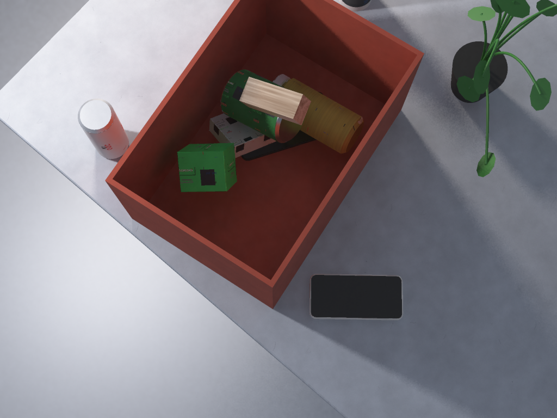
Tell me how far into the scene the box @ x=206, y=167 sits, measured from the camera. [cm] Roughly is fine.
about 123 cm
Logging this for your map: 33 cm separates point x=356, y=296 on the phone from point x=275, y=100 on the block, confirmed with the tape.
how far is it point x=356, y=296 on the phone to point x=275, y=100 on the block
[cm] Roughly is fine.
33 cm
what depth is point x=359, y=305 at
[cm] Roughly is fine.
about 130 cm
